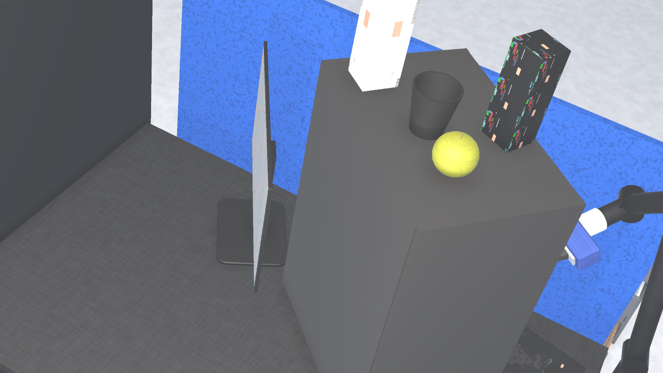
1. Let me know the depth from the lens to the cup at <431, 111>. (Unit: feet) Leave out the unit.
5
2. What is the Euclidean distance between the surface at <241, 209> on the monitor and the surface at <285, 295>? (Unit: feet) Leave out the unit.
1
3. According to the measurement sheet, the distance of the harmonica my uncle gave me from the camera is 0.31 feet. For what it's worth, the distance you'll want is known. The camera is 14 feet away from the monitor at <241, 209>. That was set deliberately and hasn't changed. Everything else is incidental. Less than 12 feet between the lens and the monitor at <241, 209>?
no
